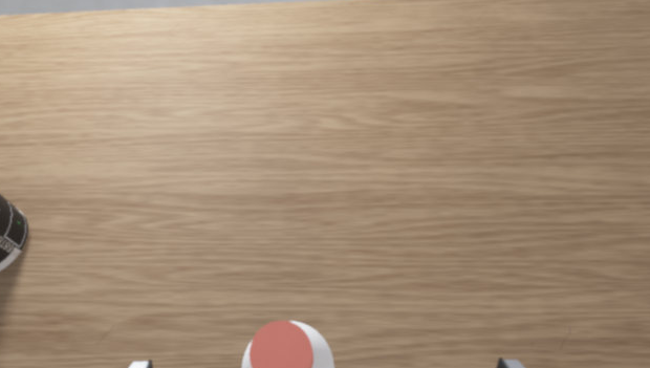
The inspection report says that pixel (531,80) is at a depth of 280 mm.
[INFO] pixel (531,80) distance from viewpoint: 280 mm
